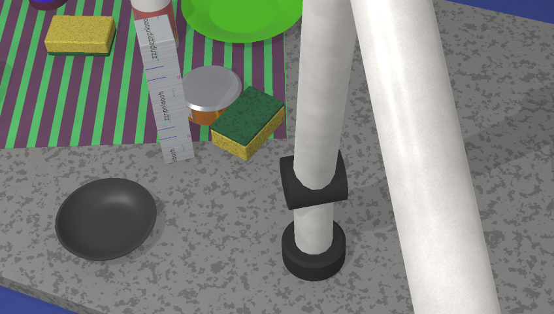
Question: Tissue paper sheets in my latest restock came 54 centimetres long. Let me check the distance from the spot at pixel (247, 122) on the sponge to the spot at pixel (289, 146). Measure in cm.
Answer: 6.3

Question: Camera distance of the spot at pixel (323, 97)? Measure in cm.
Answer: 70.4

